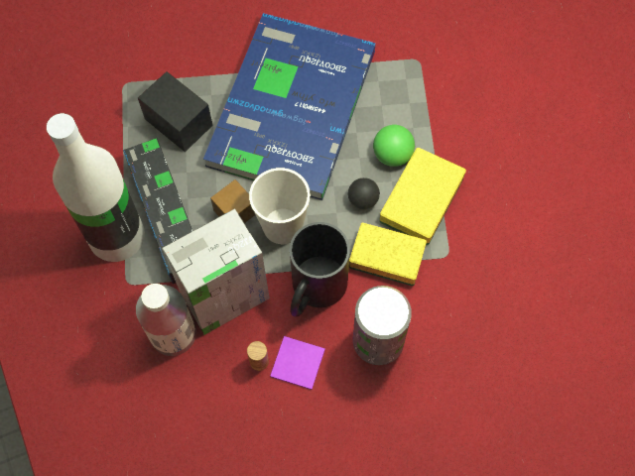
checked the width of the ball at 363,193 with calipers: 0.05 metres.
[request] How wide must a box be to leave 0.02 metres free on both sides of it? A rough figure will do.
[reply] It works out to 0.09 metres.
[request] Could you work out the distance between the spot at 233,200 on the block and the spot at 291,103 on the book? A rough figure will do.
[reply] Straight-line distance, the spot at 233,200 on the block to the spot at 291,103 on the book: 0.21 metres.
